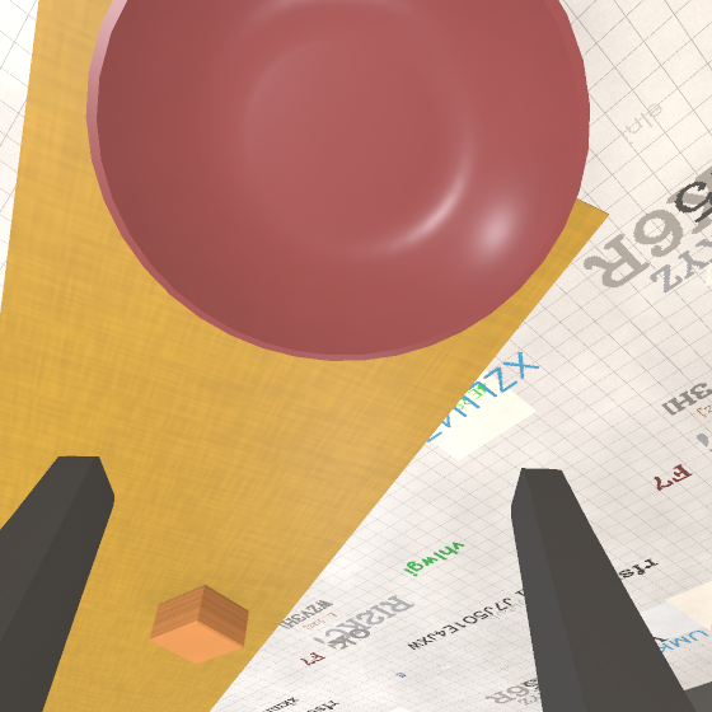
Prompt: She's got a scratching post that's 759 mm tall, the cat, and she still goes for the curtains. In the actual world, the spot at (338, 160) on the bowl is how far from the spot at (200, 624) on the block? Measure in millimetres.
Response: approximately 307 mm

